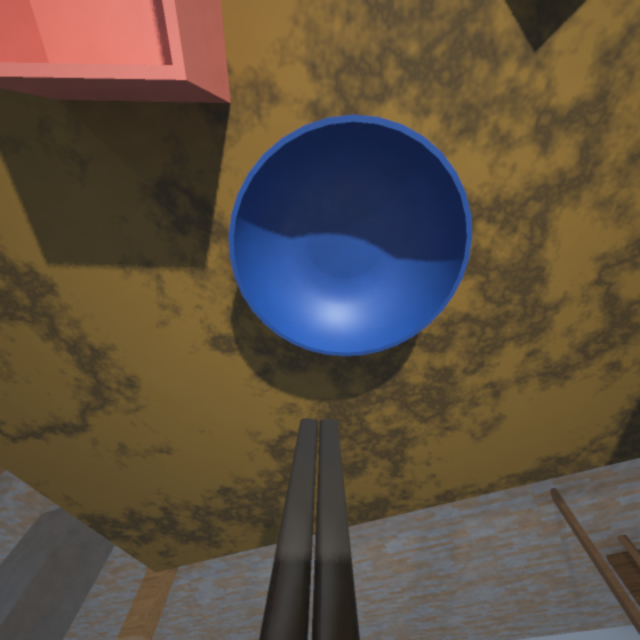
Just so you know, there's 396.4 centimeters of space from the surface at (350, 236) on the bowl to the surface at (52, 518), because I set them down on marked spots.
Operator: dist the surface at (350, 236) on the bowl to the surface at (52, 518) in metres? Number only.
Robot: 3.964
